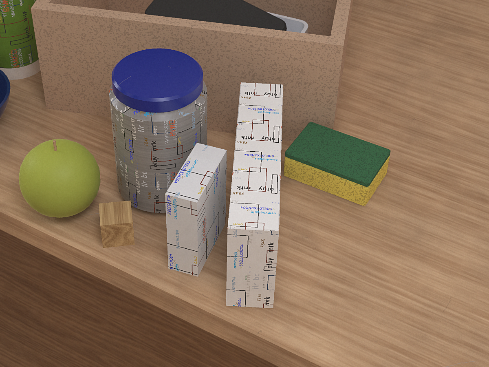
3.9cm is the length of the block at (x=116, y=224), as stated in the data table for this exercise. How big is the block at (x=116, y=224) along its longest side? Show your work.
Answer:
Real size = 3.9 cm, as given
No estimate is needed, so the answer is 3.9 cm.
